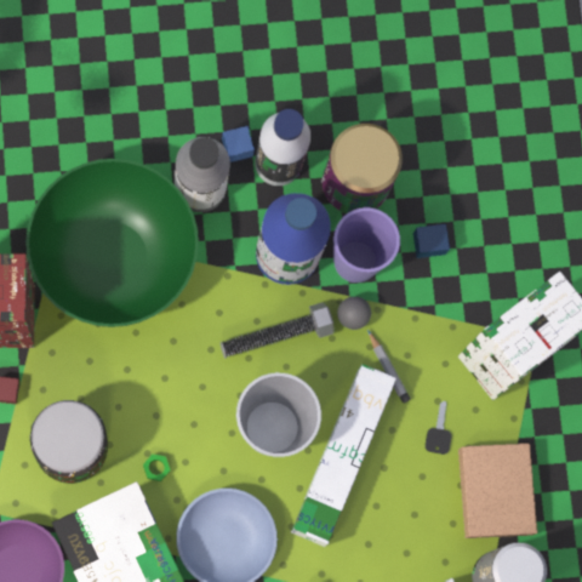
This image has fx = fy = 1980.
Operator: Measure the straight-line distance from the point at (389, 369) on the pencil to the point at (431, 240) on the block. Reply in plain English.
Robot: That's roughly 0.14 meters.
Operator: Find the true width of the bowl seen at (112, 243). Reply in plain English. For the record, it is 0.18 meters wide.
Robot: The answer is 0.18 meters.
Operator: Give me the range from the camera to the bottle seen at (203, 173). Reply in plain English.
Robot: The depth is 2.05 meters.
